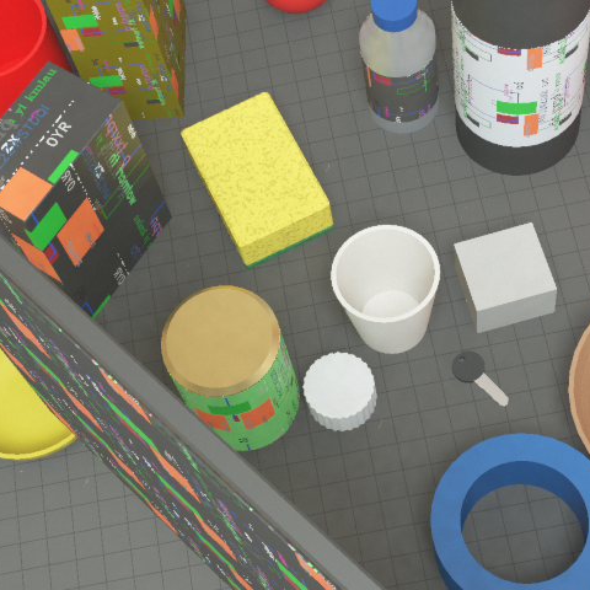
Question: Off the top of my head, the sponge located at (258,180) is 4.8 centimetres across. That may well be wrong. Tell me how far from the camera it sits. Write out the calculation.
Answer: Real size ~ 7.2 cm
Opposite edges: (212, 202), (303, 156)
Size in the image = sqrt((303 - 212)**2 + (202 - 156)**2) = 102 px
Focal length ~ 1410 px
Distance from the camera = focal length * real size / size in the image = 1410 * 7.2 / 102 = 99.5 cm
